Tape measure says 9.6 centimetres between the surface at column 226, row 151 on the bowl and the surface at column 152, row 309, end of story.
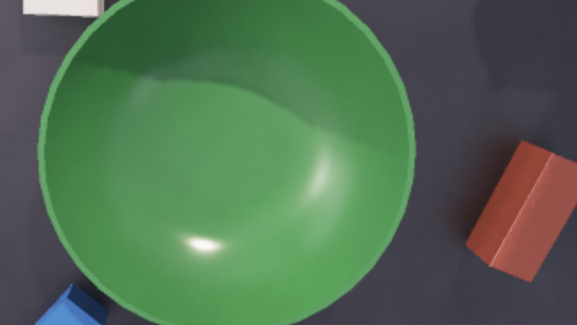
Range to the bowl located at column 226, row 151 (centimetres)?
About 35.9 centimetres

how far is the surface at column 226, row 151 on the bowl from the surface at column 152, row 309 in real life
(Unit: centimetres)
9.6 centimetres

